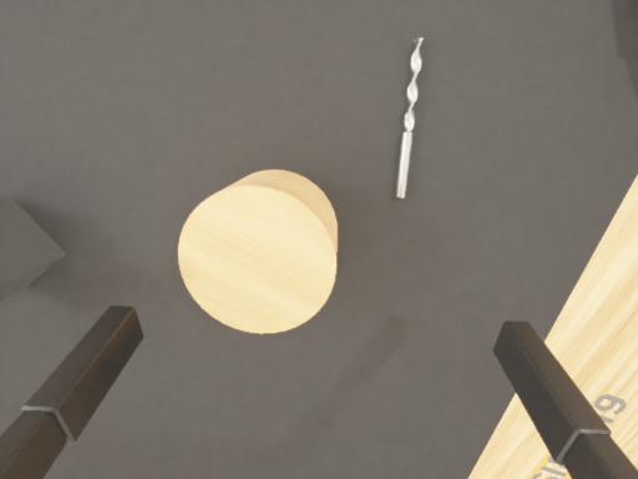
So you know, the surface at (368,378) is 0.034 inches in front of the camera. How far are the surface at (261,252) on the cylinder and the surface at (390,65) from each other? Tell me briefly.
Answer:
My estimate is 3.1 inches.
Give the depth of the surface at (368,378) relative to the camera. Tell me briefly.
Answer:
About 6.3 inches, going by the photo. Is 0.034 inches a typo?
